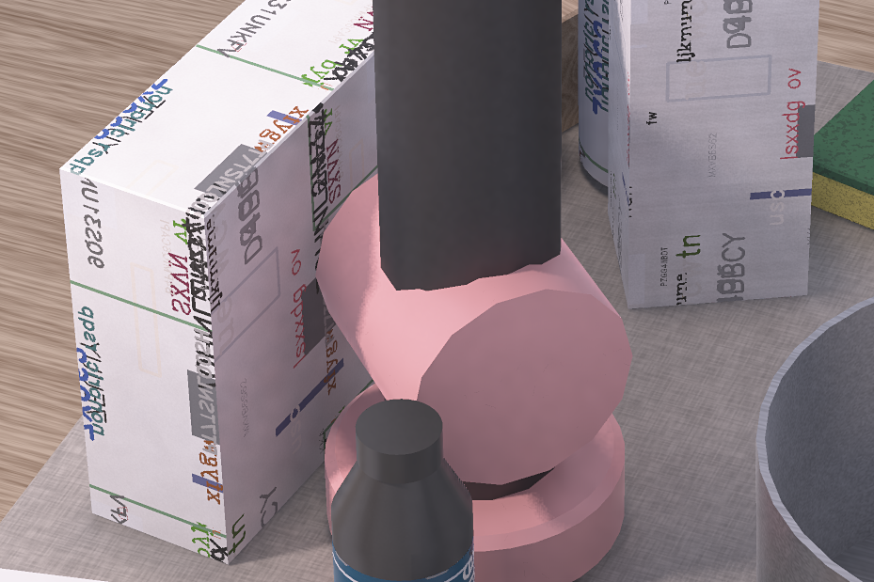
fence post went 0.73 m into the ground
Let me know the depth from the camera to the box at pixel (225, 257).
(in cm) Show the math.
Physical size: about 9.9 cm
Edges: (66, 237), (325, 229)
Size in the image = sqrt((325 - 66)^2 + (237 - 229)^2) = 259 px
Focal length: about 4120 px
Distance from the camera = focal length * physical size / size in the image = 4120 * 9.9 / 259 = 157.5 cm
